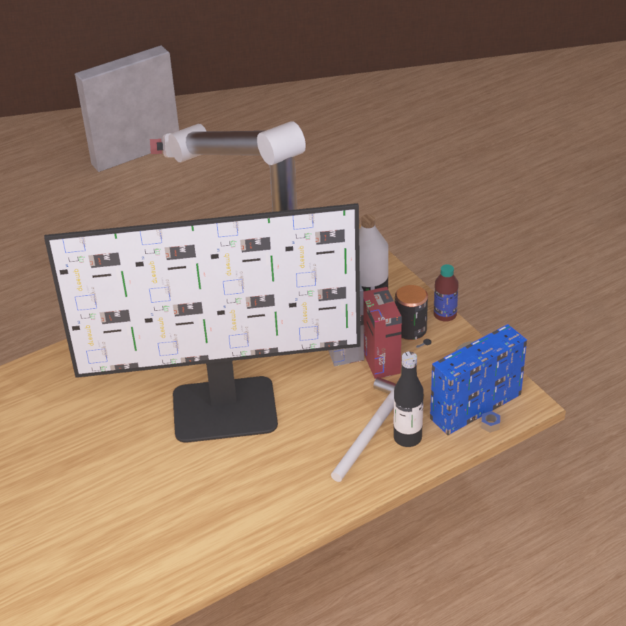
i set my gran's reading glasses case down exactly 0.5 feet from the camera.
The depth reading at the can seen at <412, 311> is 9.1 feet.
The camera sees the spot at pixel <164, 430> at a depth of 8.7 feet.
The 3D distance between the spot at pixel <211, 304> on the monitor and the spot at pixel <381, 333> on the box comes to 1.3 feet.
